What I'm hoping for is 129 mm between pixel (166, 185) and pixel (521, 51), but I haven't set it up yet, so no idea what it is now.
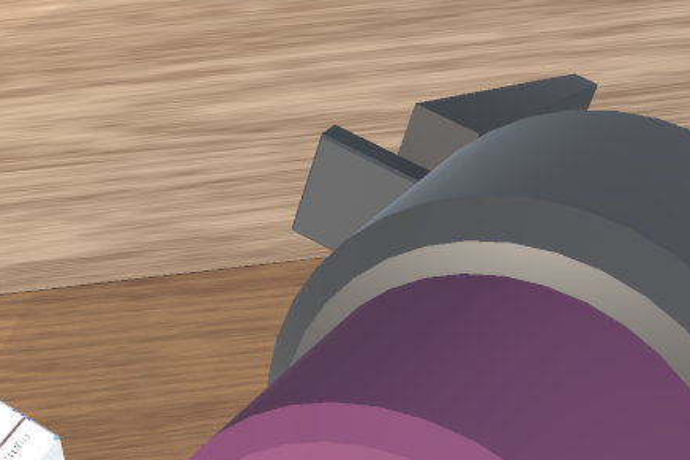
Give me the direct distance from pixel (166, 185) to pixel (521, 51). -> 175 mm
